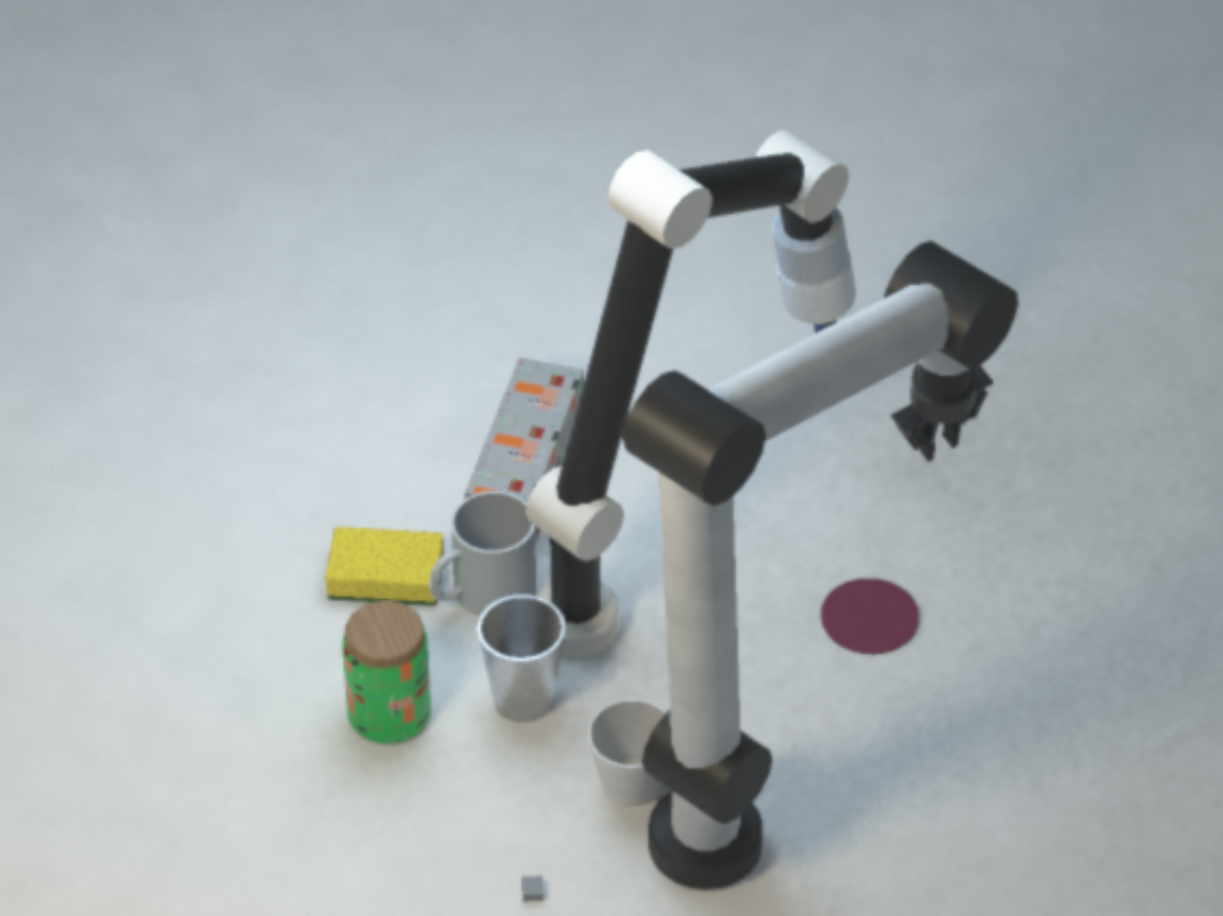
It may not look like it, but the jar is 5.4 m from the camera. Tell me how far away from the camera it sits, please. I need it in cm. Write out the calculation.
Distance ~ 540.0 cm (as stated)
So the depth is 540.0 cm.
